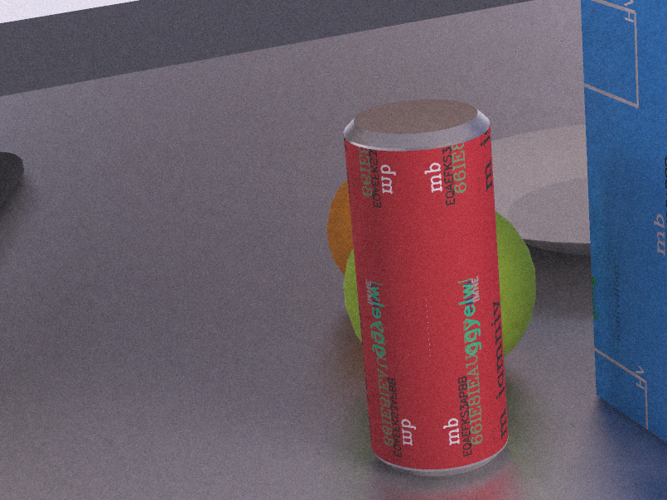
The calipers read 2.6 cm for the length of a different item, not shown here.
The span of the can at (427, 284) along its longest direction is 14 cm.
